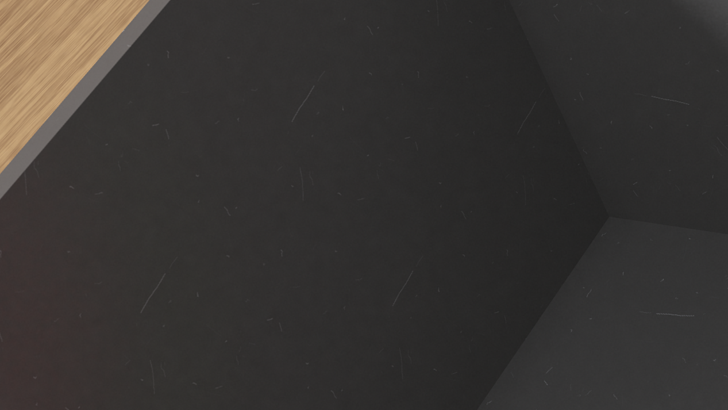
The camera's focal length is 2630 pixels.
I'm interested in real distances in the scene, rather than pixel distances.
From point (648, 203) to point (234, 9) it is 216 millimetres.
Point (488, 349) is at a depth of 931 millimetres.
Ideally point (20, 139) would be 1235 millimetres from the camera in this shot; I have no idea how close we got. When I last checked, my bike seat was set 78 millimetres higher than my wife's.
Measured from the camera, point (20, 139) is 1239 millimetres away.
